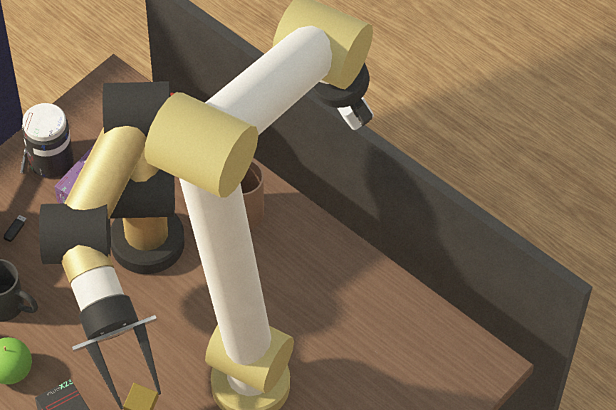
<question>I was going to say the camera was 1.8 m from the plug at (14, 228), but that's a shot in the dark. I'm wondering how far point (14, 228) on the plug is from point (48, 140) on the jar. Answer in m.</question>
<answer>approximately 0.16 m</answer>
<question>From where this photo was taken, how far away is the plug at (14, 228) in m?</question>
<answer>approximately 2.92 m</answer>
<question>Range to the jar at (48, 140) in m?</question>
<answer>approximately 2.91 m</answer>
